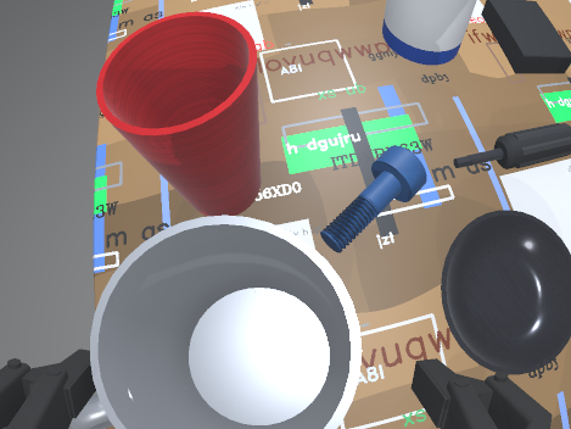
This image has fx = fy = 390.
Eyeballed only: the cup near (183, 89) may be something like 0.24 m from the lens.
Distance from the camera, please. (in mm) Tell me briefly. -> I'd say 192 millimetres.
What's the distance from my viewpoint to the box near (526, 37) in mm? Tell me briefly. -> Around 251 millimetres.
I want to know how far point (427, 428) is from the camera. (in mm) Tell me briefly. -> Approximately 180 millimetres.
